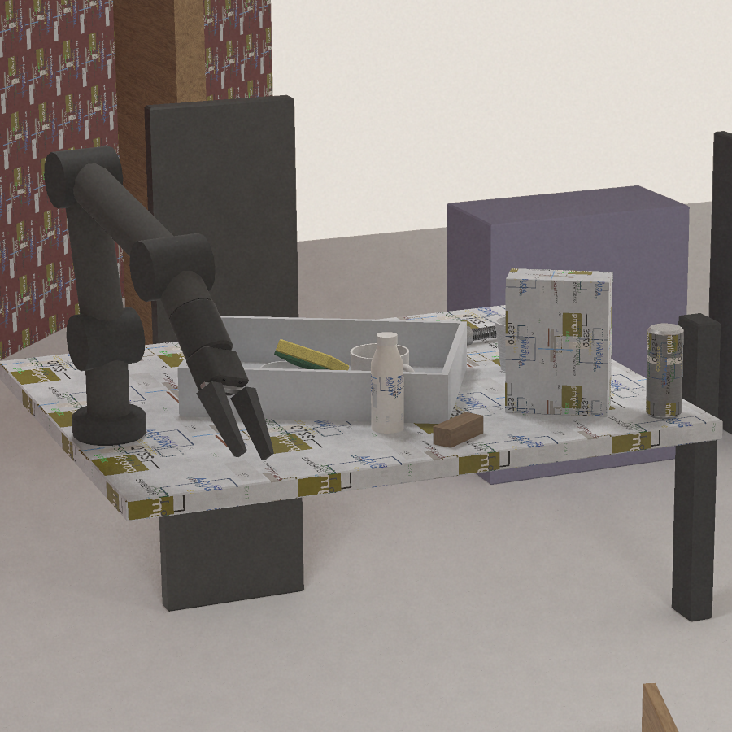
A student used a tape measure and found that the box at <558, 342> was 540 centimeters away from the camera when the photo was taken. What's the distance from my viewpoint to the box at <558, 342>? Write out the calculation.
Depth = 540.0 cm (from the question)
No estimate is needed, so the answer is 540.0 cm.
